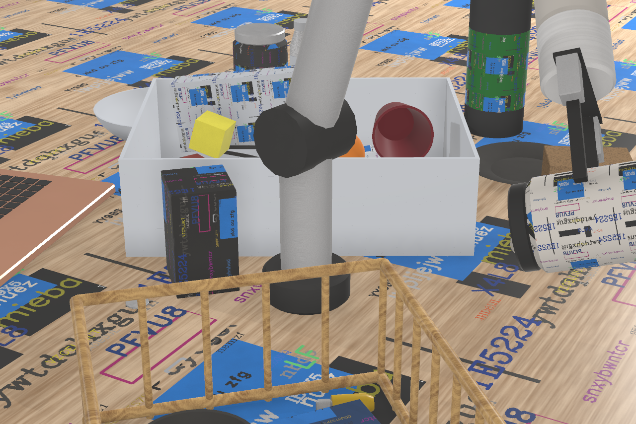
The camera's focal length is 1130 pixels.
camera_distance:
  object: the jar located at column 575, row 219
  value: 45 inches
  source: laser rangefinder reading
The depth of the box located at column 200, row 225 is 58.6 inches.
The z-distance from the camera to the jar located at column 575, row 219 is 45 inches.
